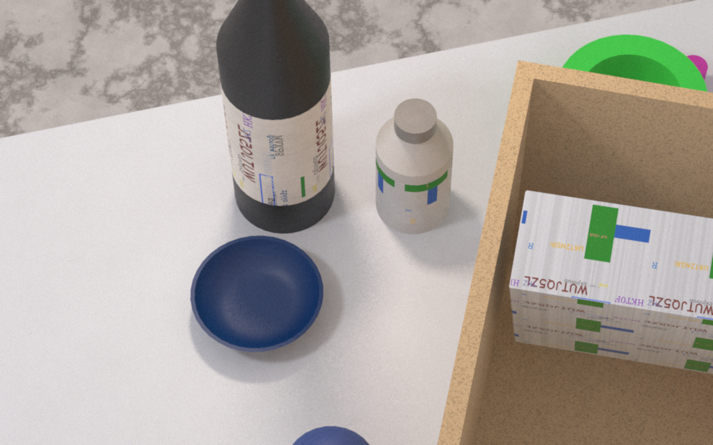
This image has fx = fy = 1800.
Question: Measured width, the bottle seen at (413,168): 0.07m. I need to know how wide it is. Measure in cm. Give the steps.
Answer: Real size ≈ 7.0 cm (your figure)
Answer: 7.0 cm
